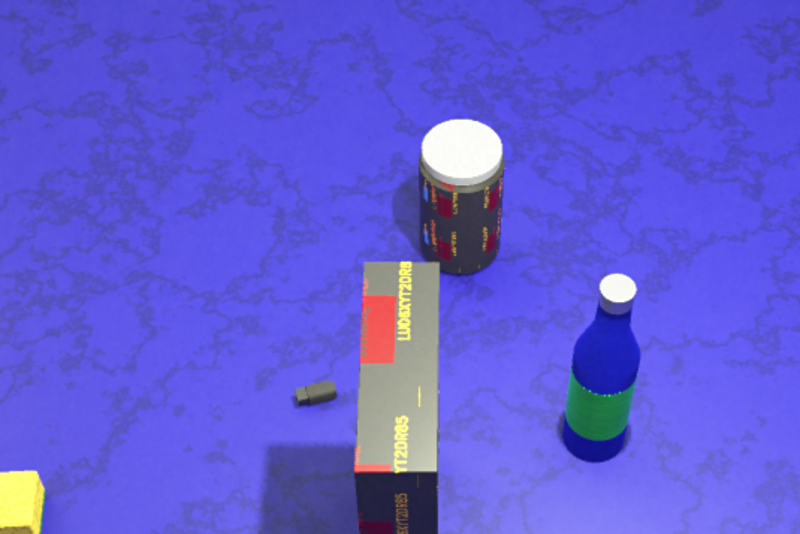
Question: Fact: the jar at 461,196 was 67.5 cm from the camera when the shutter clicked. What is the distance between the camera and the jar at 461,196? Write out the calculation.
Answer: Distance from the camera = 67.5 cm (given)
There's nothing to calculate: the depth is 67.5 cm.
